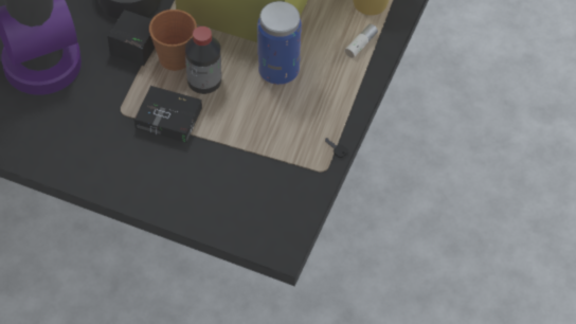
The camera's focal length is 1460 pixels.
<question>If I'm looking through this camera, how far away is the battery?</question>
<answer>It's about 8.2 ft away.</answer>
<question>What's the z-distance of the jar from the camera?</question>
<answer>Looks like 7.8 ft.</answer>
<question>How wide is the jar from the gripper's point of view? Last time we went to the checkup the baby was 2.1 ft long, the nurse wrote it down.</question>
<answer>It's about 0.2 ft across.</answer>
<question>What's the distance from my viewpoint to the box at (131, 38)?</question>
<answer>It's about 8.1 ft away.</answer>
